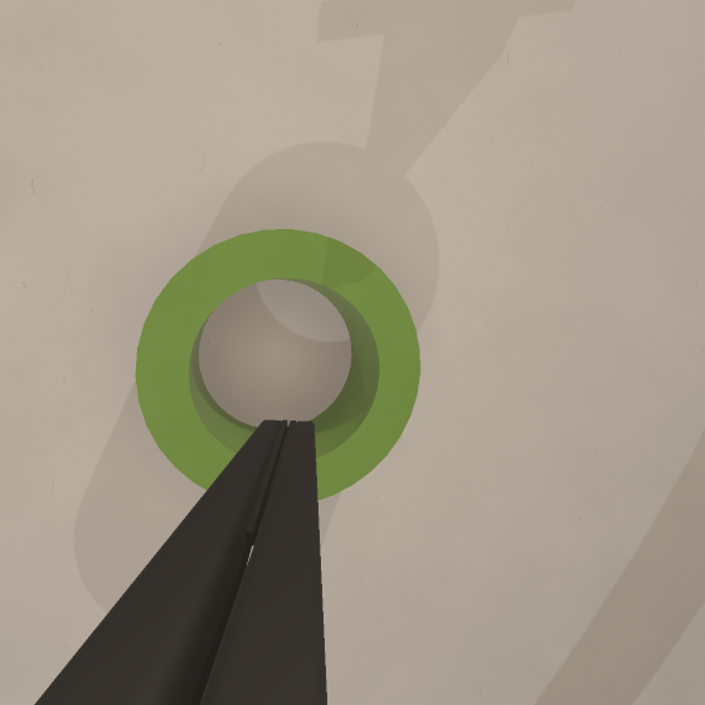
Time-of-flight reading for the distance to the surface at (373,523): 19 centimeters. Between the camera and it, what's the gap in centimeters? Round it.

19

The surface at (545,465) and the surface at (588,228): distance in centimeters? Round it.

11

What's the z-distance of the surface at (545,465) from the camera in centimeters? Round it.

21

